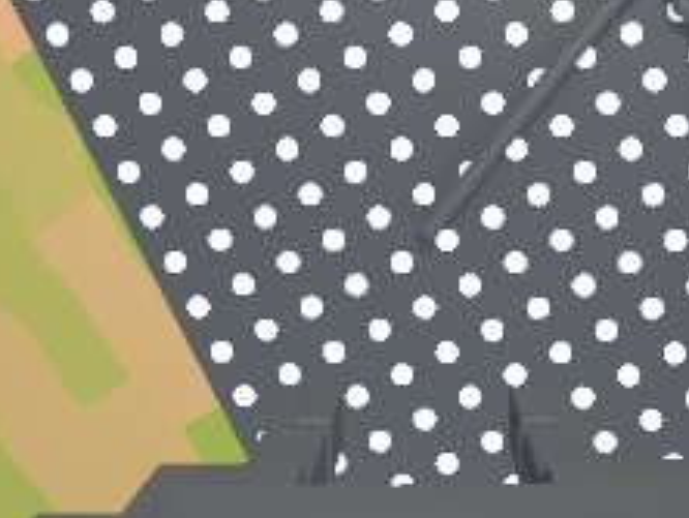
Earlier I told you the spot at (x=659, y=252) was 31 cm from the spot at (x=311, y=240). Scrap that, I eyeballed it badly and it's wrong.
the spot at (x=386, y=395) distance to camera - 28.4 cm
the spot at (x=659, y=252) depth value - 25.8 cm
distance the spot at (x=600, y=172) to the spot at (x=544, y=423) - 13.8 cm
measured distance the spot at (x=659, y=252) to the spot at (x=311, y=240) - 12.2 cm
